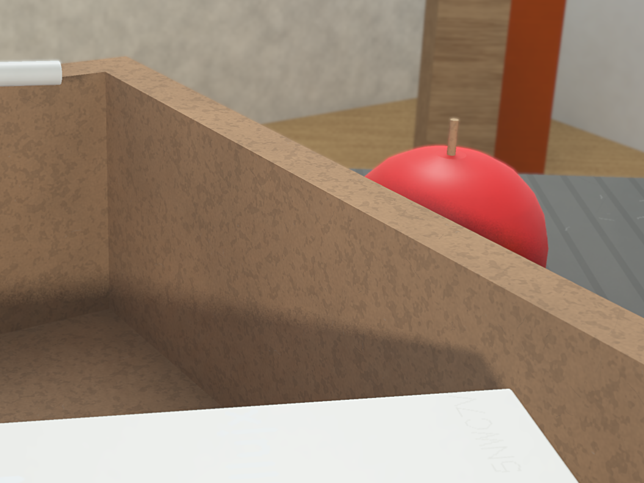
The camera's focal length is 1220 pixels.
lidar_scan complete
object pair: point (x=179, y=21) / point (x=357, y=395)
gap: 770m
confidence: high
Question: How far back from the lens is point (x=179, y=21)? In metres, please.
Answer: Approximately 3.33m.

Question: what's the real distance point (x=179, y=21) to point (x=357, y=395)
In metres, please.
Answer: That 770m doesn't fit this picture. I'd estimate 3.16m.

